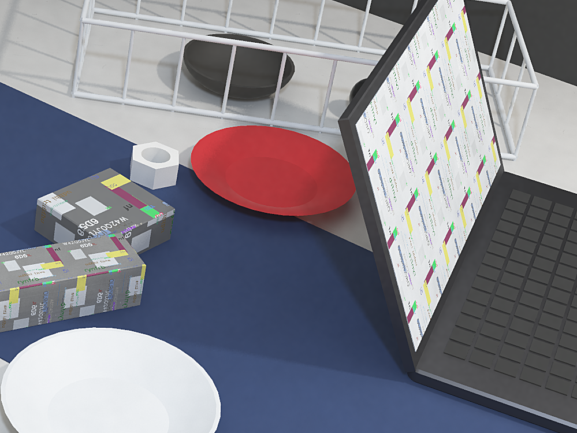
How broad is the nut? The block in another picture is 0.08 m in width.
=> I'd put it at 0.04 m.
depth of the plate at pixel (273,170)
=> It's roughly 1.3 m from the lens.
